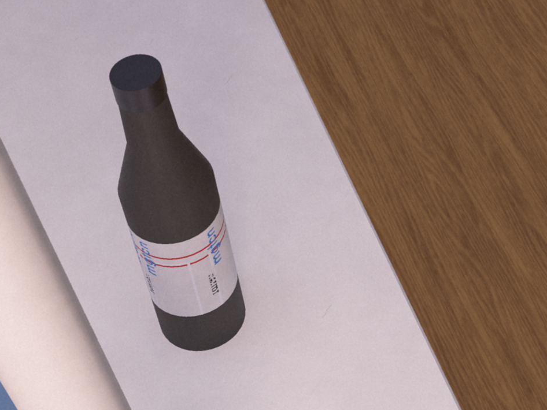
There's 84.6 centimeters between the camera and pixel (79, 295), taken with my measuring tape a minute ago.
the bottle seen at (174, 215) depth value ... 71.3 centimeters
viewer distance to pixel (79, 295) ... 84.6 centimeters
